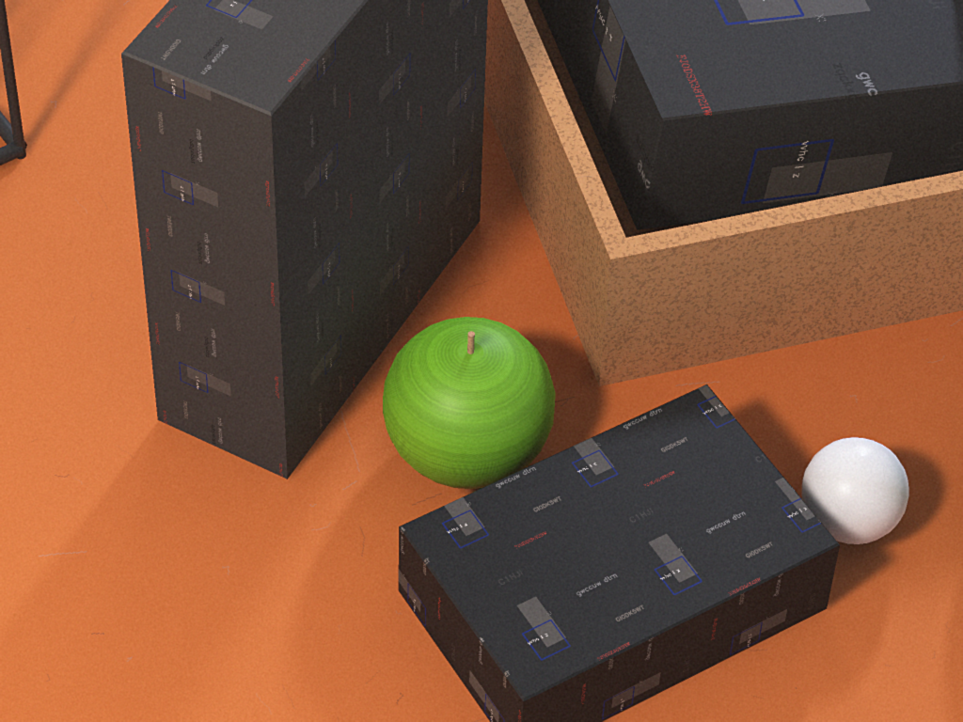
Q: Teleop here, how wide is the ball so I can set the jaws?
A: 37 mm
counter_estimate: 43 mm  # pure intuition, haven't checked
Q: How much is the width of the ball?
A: 37 mm
